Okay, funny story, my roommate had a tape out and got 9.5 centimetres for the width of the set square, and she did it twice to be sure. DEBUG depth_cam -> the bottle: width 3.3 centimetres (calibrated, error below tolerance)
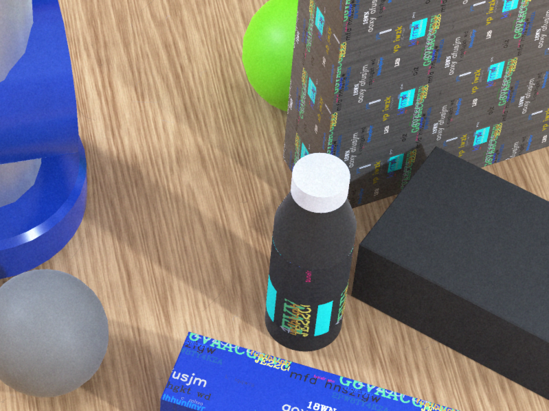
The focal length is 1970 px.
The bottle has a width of 3.3 centimetres.
